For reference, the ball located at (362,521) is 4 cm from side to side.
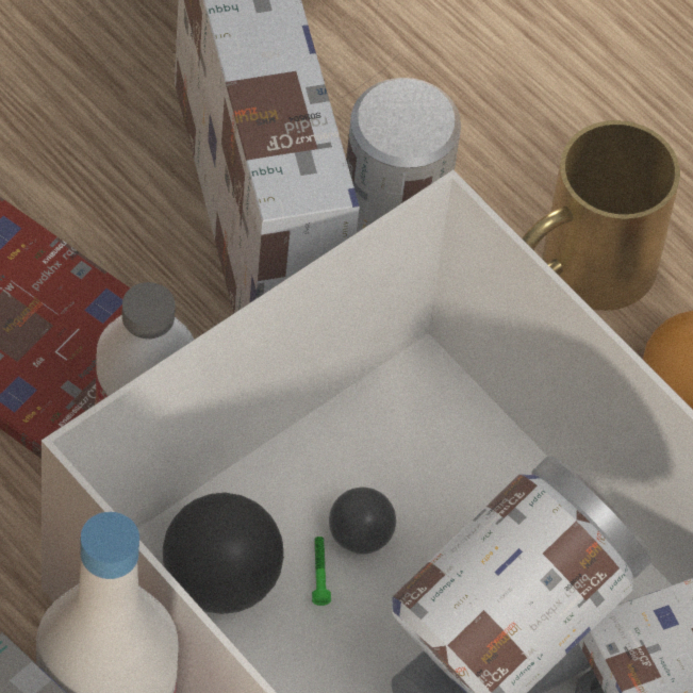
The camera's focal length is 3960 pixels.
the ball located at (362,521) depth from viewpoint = 240 cm.
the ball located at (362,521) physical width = 4 cm.
